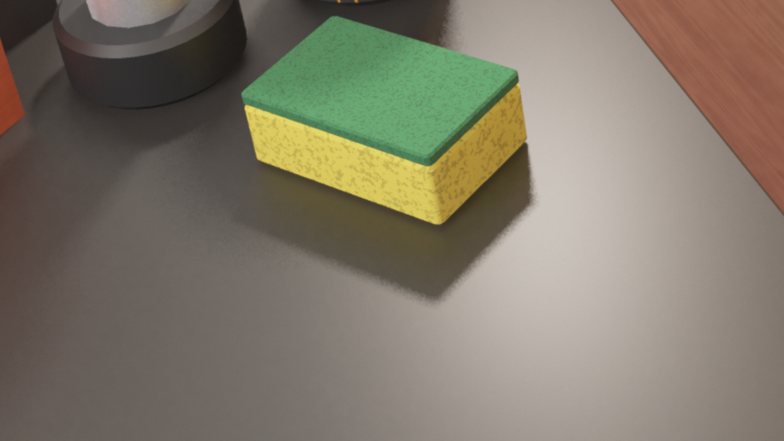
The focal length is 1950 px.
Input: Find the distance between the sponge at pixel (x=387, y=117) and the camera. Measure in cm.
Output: 77.1 cm
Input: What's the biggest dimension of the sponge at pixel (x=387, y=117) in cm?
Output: 10.7 cm
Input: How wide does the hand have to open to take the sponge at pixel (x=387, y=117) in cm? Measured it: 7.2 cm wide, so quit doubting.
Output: 7.2 cm
